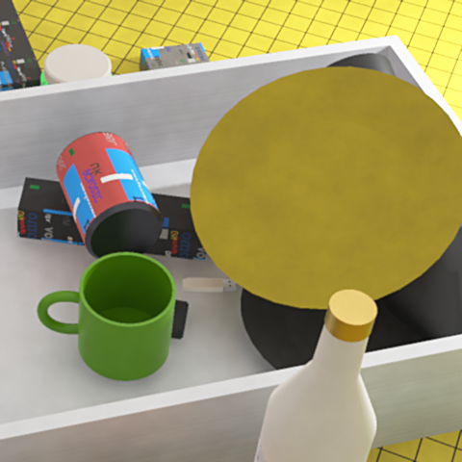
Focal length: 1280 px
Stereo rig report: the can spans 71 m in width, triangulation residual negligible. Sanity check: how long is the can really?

That's around 122 millimeters.

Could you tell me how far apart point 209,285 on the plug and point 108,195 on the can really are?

Just about 149 millimeters.

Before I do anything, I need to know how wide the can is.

It looks closer to 71 millimeters, so I'd double-check that 71 m.

